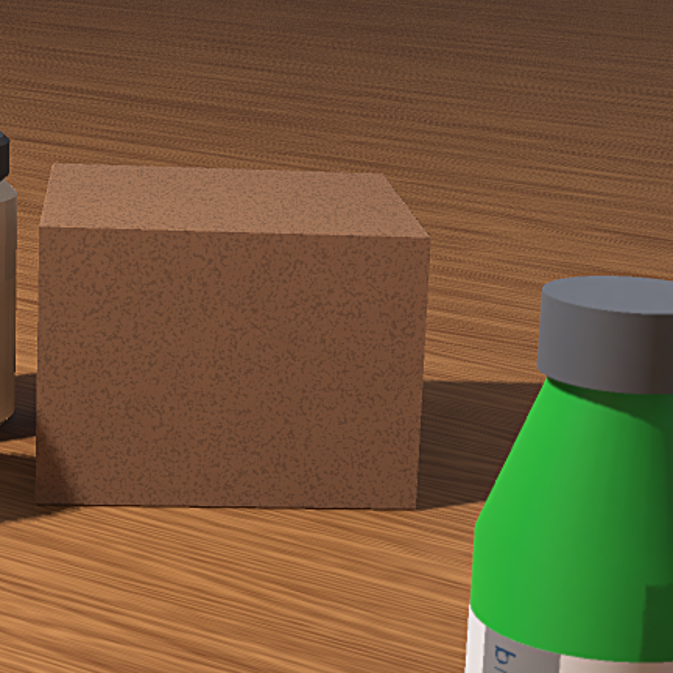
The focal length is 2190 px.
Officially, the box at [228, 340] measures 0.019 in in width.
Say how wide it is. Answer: 0.019 in can't be right. It looks like about 4.7 in.
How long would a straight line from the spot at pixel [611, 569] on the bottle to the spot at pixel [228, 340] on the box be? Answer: 13.3 in.
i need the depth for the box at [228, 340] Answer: 26.4 in.
